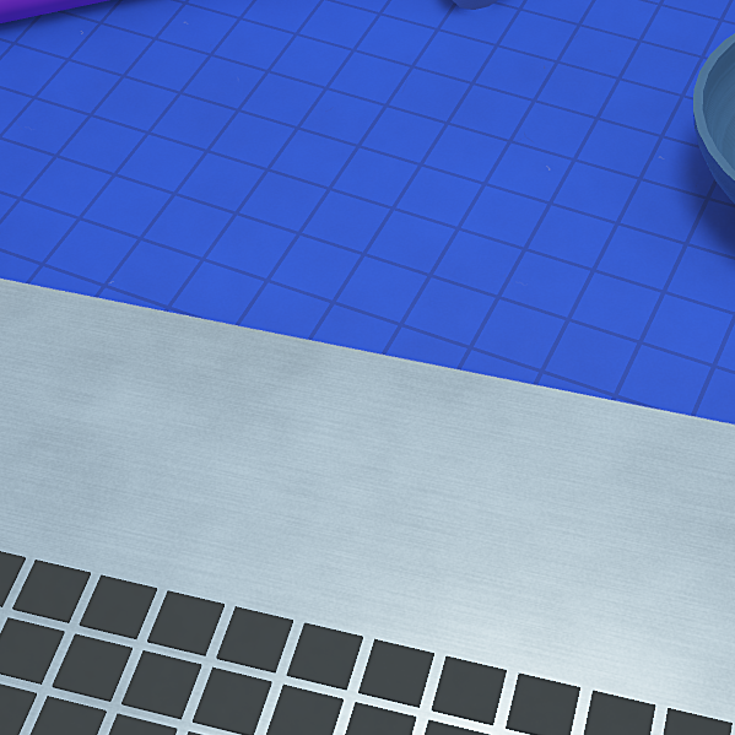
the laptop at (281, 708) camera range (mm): 386
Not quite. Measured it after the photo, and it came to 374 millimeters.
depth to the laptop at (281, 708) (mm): 374
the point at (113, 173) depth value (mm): 518
